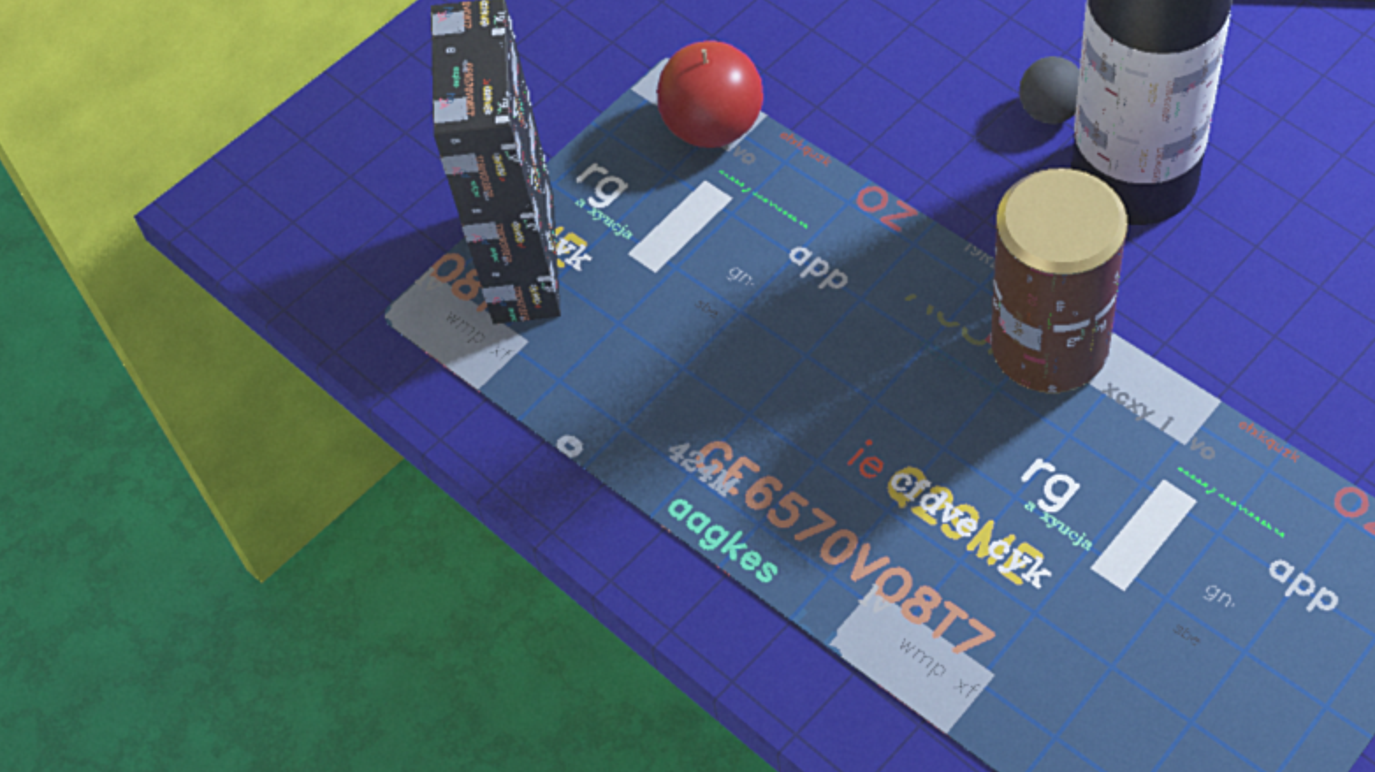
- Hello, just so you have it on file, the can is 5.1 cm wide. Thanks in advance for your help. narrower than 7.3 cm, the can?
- Yes.
